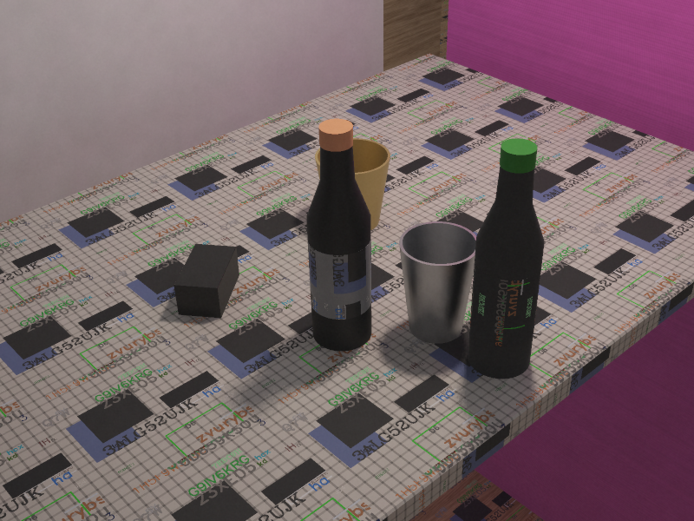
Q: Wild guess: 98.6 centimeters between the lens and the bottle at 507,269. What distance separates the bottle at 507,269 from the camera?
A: around 79.6 centimeters
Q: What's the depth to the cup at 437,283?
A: around 85.9 centimeters
